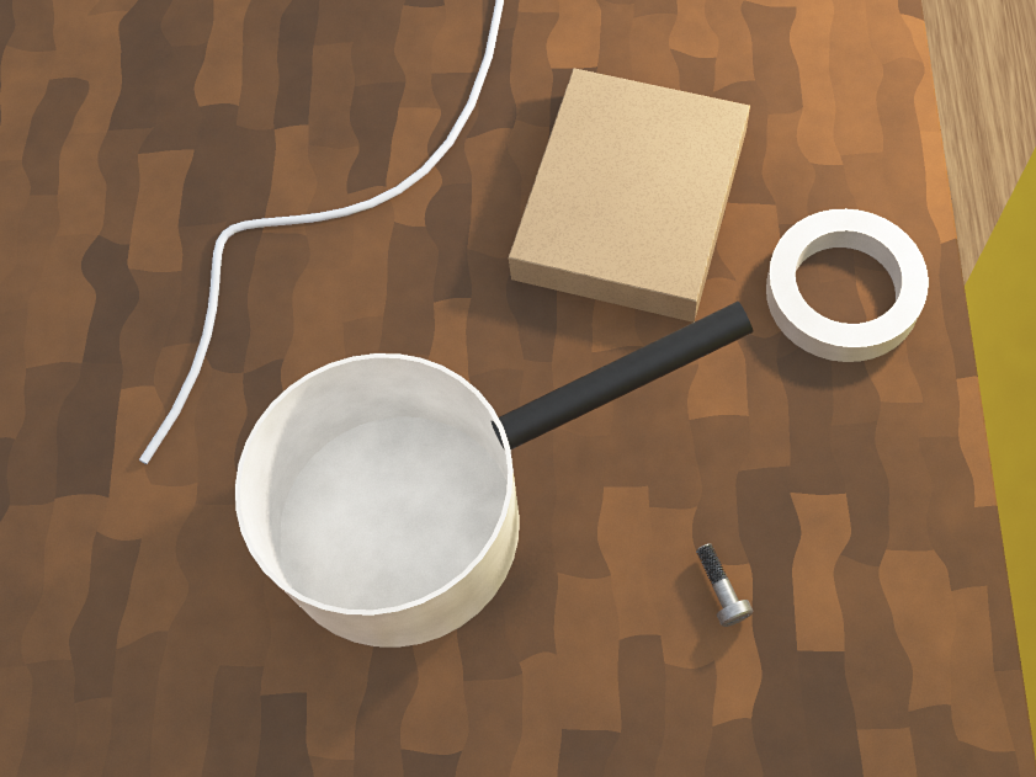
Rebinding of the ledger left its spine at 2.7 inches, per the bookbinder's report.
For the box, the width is 5.5 inches.
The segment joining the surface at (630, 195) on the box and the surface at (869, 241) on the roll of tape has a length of 7 inches.
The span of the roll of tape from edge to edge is 4.4 inches.
